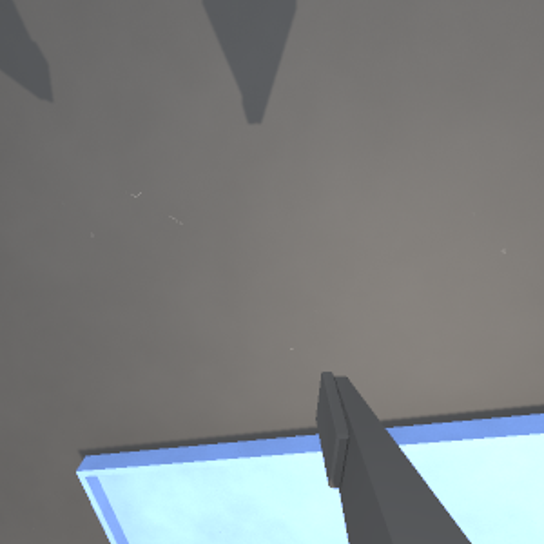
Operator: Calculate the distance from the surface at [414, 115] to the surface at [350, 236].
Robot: It comes to 5.4 centimetres.
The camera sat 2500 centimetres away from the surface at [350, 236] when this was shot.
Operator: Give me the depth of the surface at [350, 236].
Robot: That 2500 centimetres doesn't fit this picture. I'd estimate 19 centimetres.
